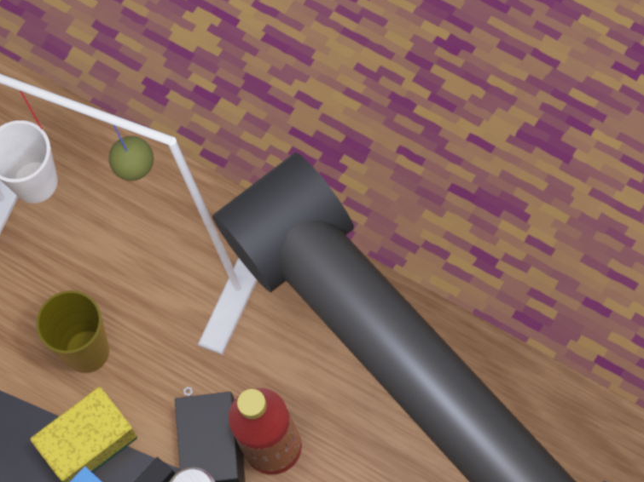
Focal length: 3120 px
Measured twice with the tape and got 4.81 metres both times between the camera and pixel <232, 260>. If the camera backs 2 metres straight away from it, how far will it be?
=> That would be 6.81 metres.
